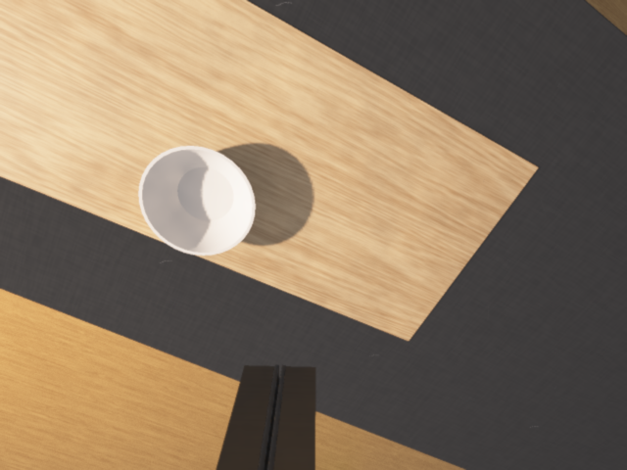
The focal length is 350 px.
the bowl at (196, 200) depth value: 37cm
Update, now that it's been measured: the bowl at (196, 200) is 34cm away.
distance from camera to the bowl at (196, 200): 34cm
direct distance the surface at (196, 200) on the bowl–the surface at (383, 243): 20cm
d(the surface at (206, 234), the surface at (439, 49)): 27cm
